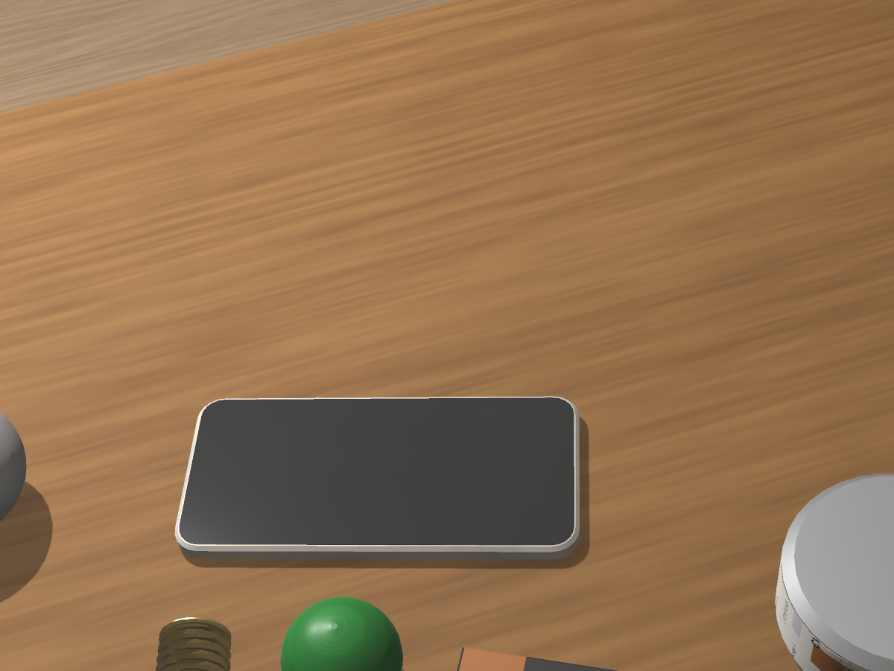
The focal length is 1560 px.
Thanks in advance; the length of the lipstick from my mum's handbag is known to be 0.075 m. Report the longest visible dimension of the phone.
0.156 m
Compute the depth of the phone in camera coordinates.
0.614 m
